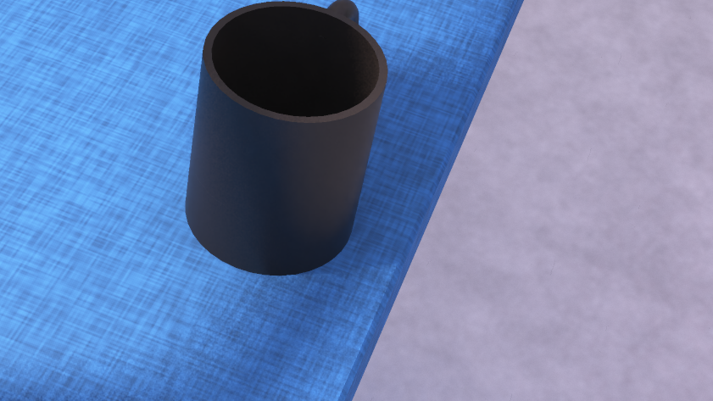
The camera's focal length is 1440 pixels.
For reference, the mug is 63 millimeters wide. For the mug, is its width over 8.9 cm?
no
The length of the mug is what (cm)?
It's 10 cm long.
